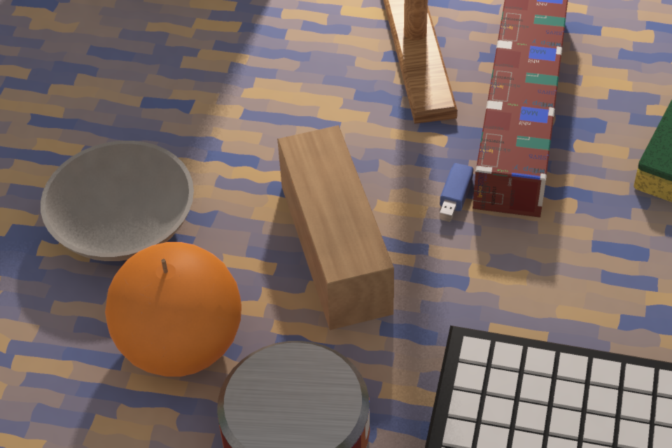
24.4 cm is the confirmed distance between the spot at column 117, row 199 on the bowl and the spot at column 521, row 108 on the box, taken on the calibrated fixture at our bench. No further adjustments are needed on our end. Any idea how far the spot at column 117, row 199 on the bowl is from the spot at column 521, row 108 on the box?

24.4 cm

